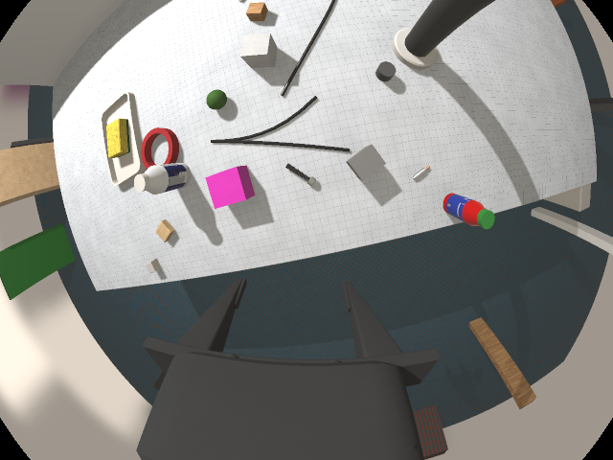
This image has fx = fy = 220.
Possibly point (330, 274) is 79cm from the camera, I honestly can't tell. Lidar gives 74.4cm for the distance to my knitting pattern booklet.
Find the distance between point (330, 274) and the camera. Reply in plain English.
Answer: The depth of point (330, 274) is 148.2cm.
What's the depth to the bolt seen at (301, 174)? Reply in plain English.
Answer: The depth at the bolt seen at (301, 174) is 38.6cm.
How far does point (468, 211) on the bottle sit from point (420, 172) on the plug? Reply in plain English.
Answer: Taking depth into account, point (420, 172) on the plug and point (468, 211) on the bottle are 11.4cm apart.
